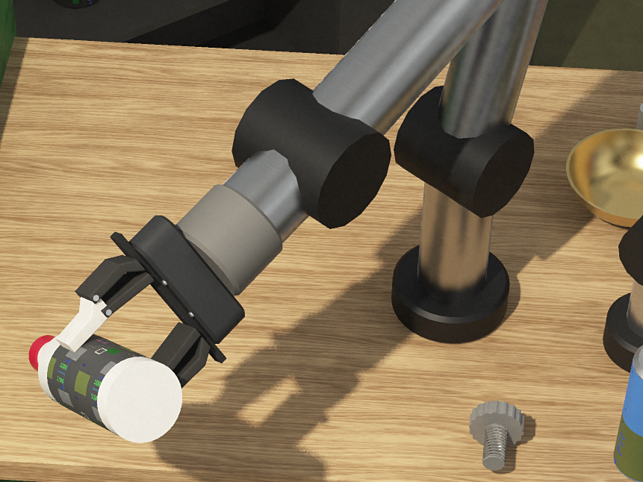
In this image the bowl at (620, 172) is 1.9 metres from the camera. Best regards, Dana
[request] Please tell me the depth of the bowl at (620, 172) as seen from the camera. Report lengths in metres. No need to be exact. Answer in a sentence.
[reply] Measured from the camera, the bowl at (620, 172) is 1.9 metres away.
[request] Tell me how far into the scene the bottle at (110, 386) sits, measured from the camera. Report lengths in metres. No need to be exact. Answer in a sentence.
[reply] Relative to the camera, the bottle at (110, 386) sits at a depth of 1.3 metres.
